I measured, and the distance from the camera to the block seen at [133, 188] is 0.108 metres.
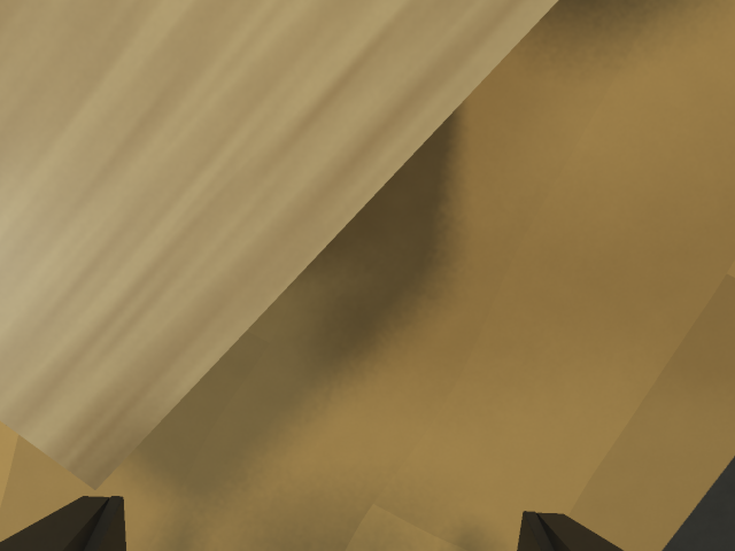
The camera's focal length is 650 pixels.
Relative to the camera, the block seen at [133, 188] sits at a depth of 0.108 metres.
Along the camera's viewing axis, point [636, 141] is 0.212 metres out.
